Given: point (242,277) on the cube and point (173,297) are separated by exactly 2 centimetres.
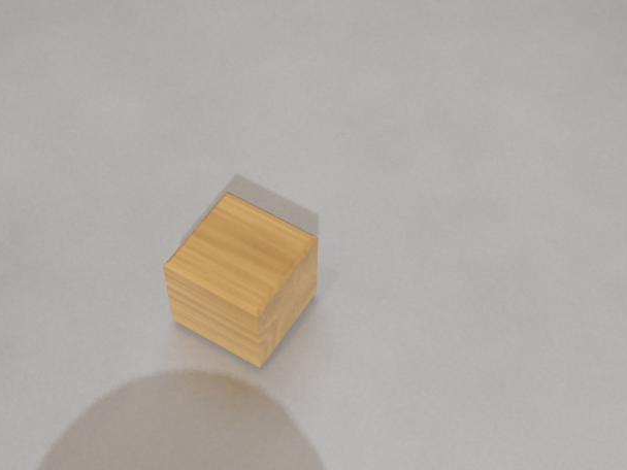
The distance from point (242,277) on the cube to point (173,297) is 2 centimetres.
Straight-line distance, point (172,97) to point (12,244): 6 centimetres.
